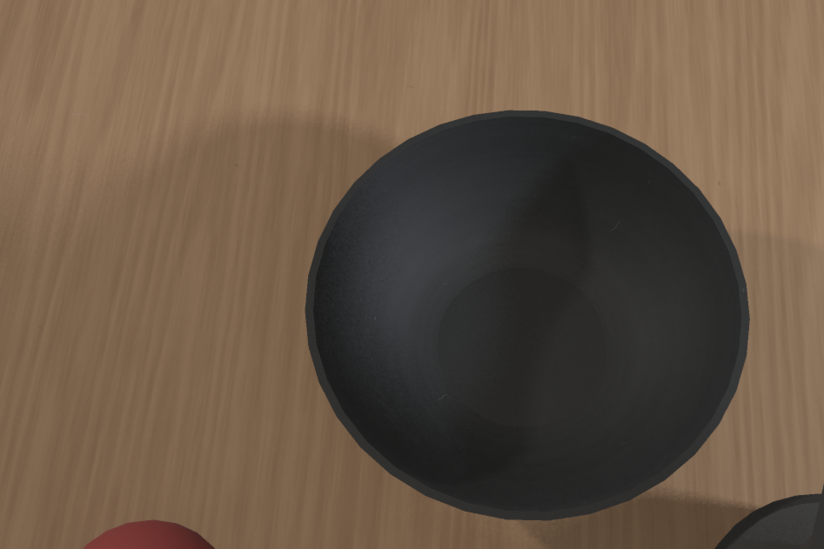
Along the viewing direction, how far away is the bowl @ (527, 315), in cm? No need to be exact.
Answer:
50 cm
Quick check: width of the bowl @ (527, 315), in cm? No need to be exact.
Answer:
16 cm
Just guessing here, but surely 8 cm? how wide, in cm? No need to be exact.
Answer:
16 cm
